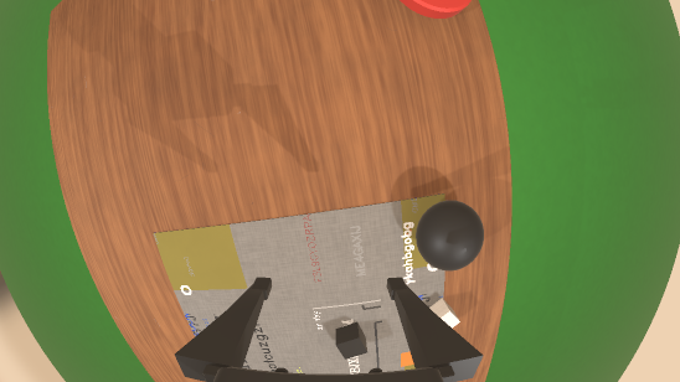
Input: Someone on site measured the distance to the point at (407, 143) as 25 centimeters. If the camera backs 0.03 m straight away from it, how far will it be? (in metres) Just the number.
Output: 0.28
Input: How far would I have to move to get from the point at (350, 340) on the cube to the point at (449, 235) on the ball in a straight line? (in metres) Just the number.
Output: 0.162
